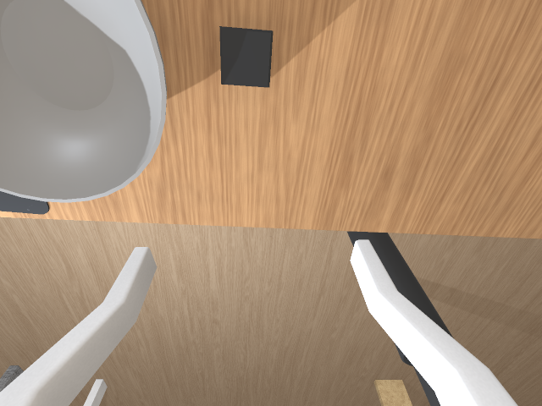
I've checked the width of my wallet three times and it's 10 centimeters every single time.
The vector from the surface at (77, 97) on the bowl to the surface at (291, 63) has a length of 18 centimeters.
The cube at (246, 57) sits 18 centimeters from the camera.
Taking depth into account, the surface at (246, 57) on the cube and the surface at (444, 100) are 18 centimeters apart.
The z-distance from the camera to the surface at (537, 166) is 28 centimeters.
